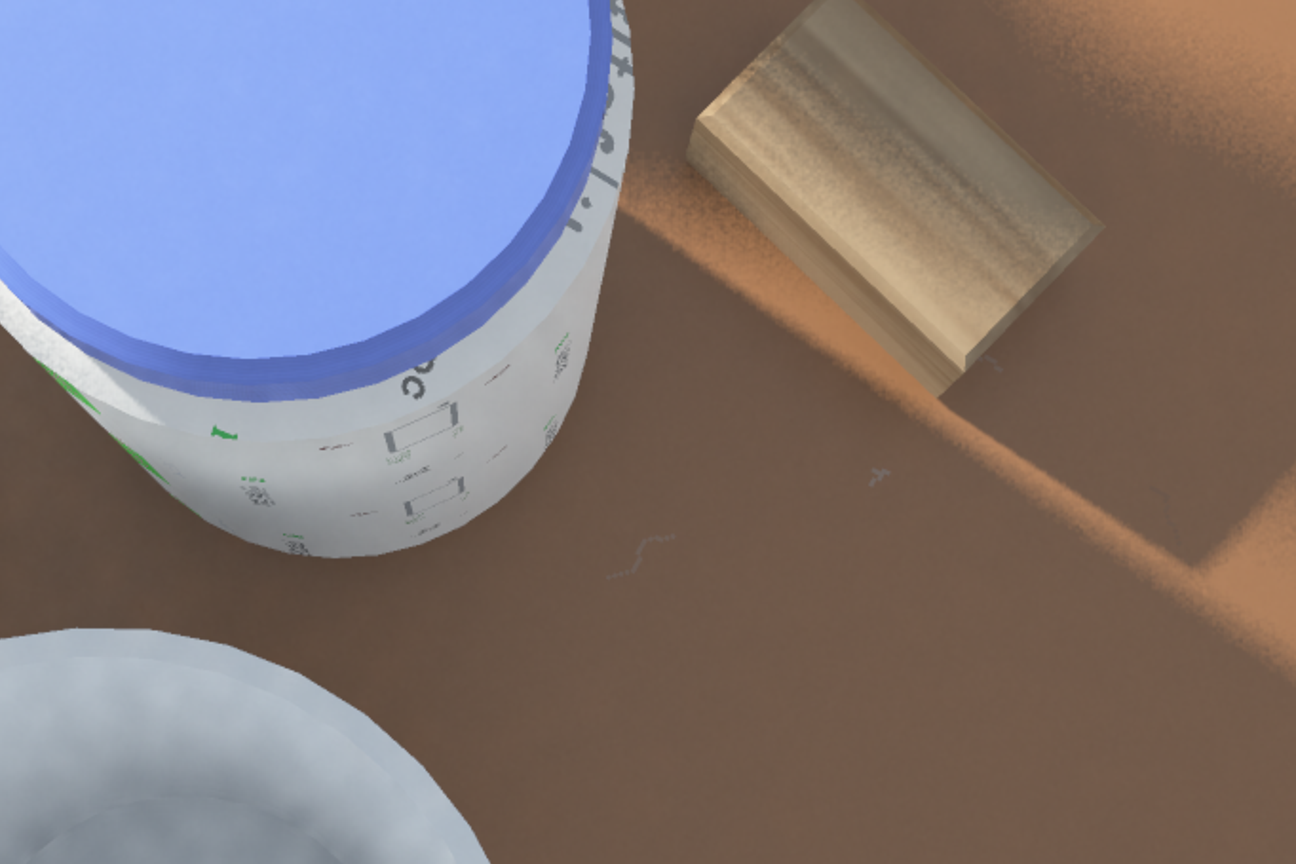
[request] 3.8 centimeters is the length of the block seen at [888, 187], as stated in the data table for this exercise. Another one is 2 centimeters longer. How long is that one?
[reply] 5.8 centimeters.
